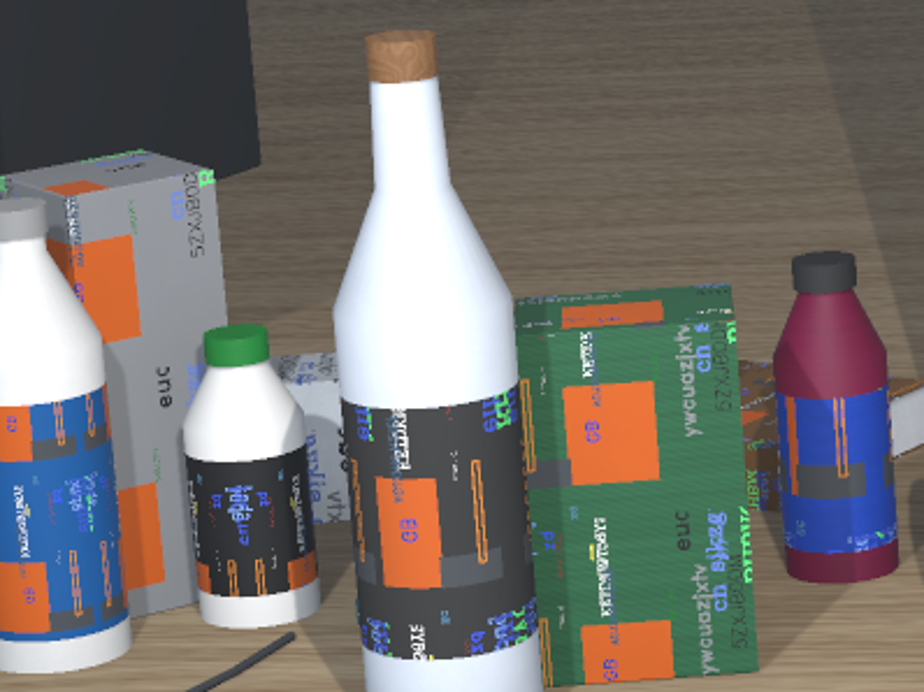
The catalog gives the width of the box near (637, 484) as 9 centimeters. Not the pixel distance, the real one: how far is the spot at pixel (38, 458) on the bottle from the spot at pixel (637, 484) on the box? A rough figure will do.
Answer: I get 27 centimeters.
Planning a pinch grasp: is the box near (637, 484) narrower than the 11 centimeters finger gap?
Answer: yes
